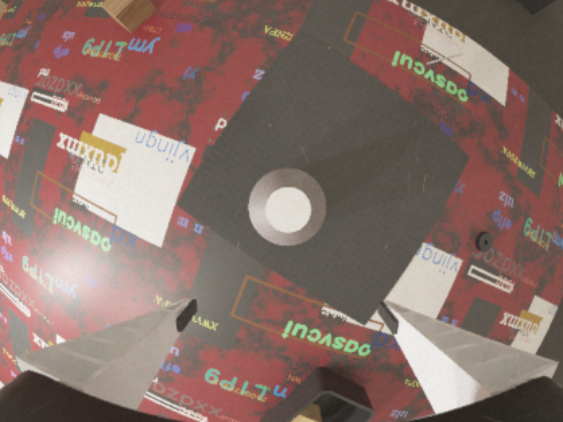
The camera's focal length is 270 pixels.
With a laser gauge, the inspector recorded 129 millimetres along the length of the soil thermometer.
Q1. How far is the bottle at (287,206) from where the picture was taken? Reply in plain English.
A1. Somewhere near 179 millimetres.

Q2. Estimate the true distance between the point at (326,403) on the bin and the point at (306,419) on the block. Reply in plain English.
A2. About 52 millimetres.

